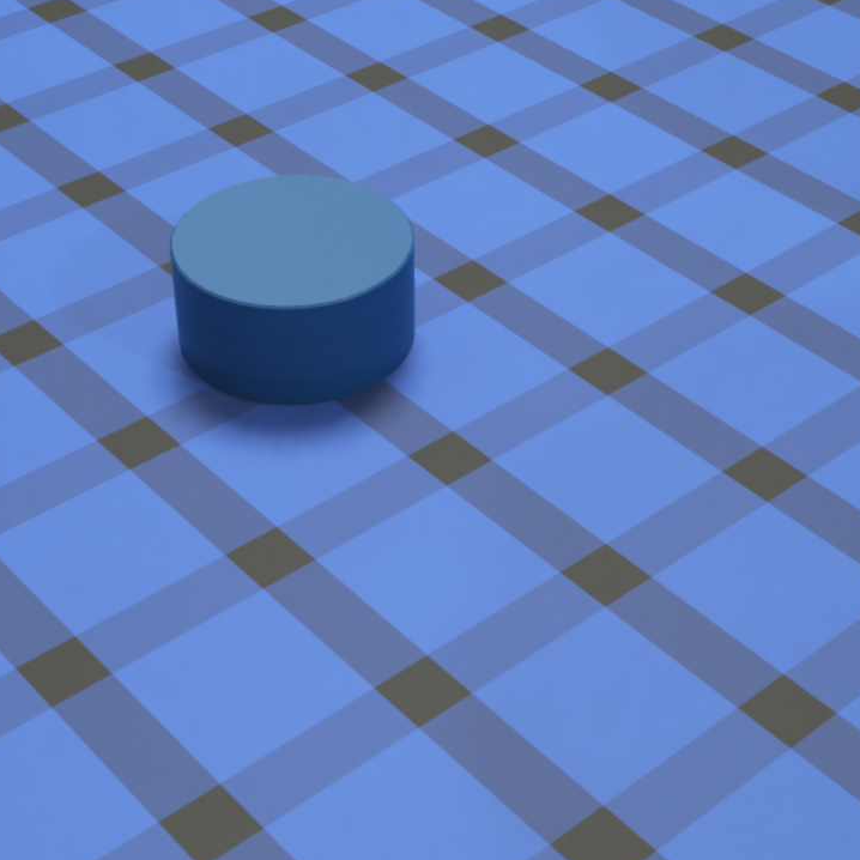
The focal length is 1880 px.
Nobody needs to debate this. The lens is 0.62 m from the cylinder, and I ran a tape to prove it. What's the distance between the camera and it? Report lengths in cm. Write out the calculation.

Distance from the camera ≈ 62.0 cm, as given
No estimate is needed, so the answer is 62.0 cm.
